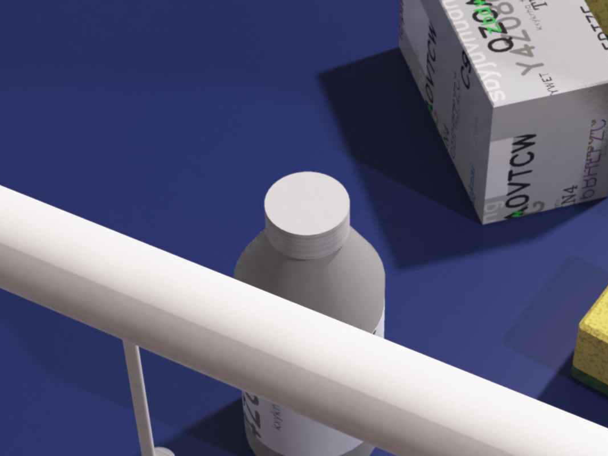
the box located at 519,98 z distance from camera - 70.5 centimetres
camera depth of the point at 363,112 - 80.9 centimetres
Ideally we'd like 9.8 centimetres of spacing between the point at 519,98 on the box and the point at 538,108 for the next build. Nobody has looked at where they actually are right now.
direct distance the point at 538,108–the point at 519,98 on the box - 1.1 centimetres
